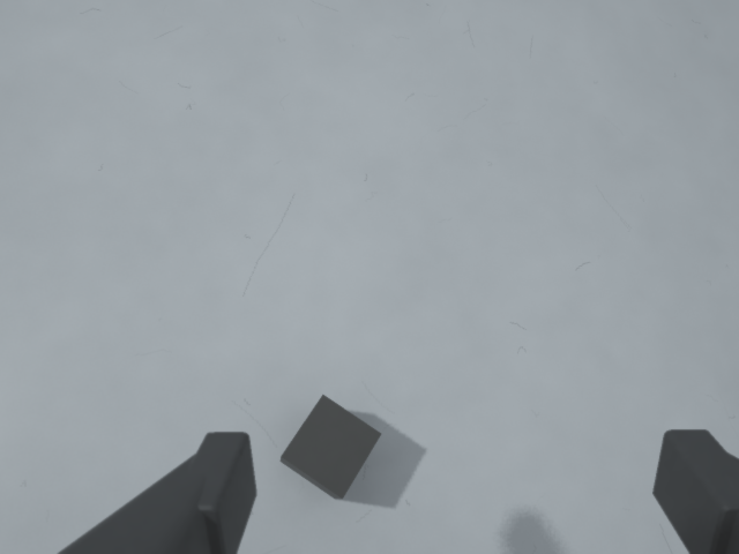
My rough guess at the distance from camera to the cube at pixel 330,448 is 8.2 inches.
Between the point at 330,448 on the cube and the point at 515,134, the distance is 8 inches.
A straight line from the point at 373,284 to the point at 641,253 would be 5.9 inches long.
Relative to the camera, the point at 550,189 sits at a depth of 11.4 inches.
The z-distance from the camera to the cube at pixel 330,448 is 7.6 inches.
